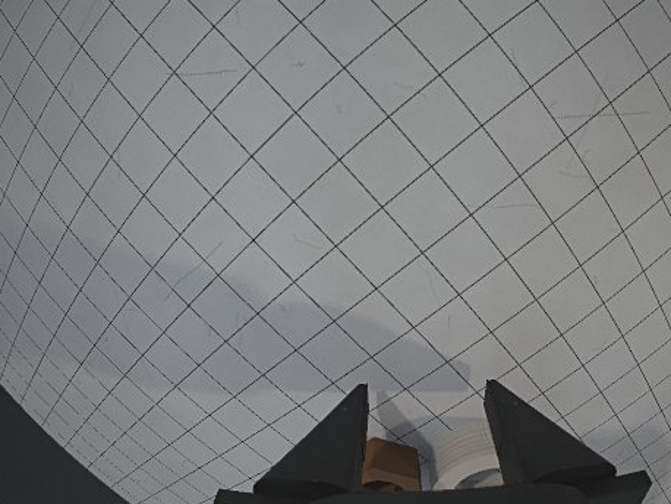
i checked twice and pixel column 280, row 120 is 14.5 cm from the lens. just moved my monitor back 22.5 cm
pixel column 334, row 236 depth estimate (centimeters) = 15.8
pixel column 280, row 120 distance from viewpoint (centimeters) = 14.5
